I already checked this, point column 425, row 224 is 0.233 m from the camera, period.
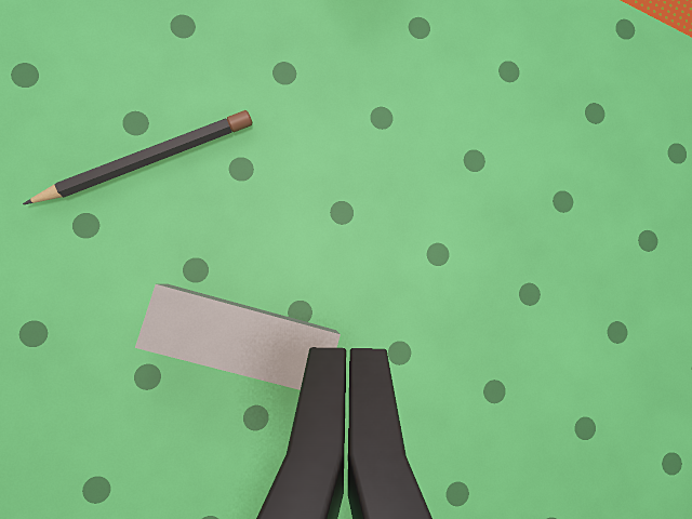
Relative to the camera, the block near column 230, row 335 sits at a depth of 0.198 m.
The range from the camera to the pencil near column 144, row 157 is 0.209 m.
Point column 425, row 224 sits 0.233 m from the camera.
